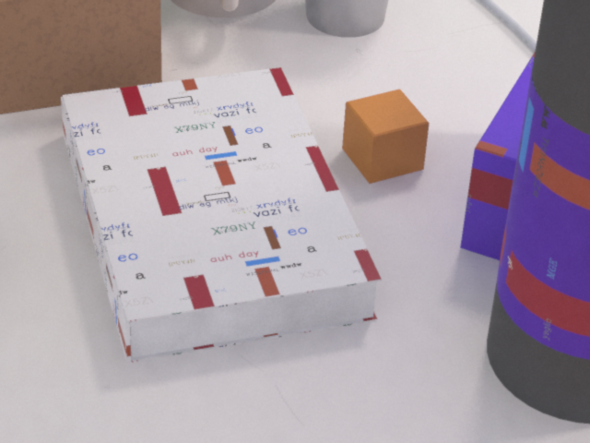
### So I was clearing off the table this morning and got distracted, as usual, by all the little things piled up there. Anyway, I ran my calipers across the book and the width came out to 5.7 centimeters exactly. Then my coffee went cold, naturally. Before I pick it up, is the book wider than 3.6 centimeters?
Yep

